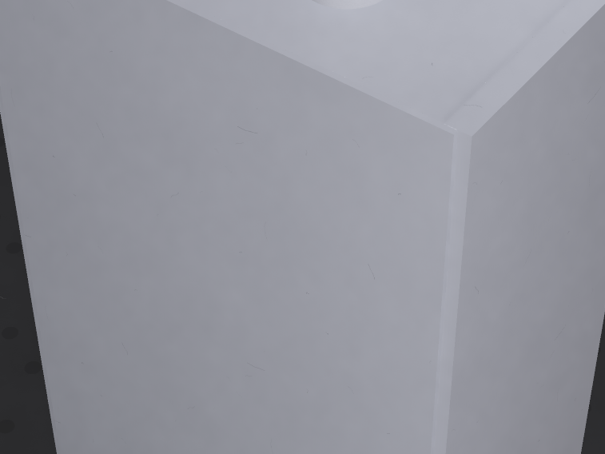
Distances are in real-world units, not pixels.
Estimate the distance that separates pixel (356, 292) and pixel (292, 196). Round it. Roughly 7 centimetres
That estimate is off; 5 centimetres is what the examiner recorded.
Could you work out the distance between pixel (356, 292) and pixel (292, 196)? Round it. 5 centimetres
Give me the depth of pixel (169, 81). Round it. Roughly 74 centimetres
